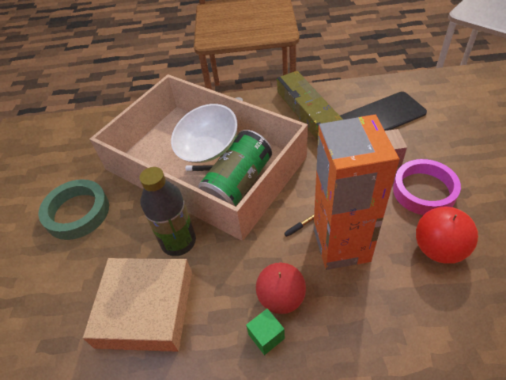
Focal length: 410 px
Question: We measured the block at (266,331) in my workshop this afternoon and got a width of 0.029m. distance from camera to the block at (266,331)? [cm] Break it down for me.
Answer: True span = 2.9 cm (given)
Opposite edges: (254, 340), (277, 322)
Span in pixels = sqrt((277 - 254)^2 + (340 - 322)^2) = 29 px
Depth = focal length * true span / span in pixels = 410 * 2.9 / 29 = 41.0 cm
